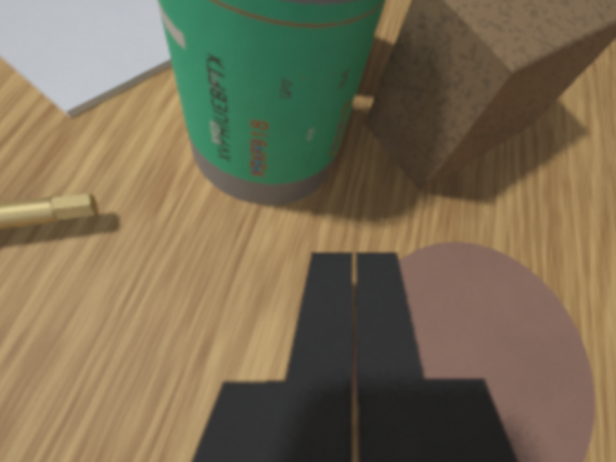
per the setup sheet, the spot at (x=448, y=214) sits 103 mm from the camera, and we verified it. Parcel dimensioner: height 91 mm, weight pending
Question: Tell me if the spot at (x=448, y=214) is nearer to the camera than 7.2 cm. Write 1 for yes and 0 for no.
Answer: 0

